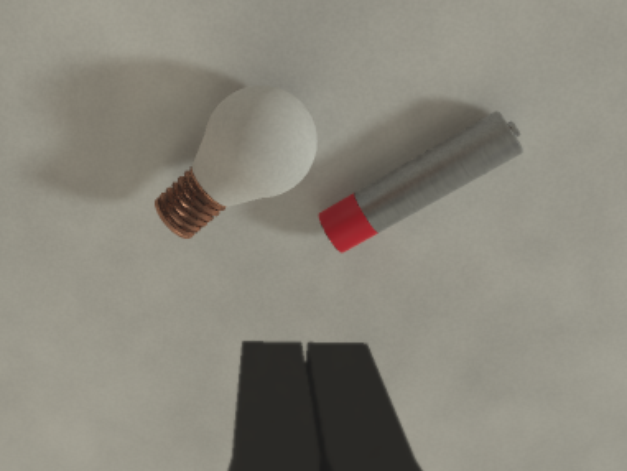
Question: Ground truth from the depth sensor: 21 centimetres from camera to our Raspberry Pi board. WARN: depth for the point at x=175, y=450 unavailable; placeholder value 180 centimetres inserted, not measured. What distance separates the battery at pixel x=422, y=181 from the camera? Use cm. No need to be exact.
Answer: approximately 18 centimetres

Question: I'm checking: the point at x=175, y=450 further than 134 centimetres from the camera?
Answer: no

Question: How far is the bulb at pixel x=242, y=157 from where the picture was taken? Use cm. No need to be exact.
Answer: approximately 16 centimetres

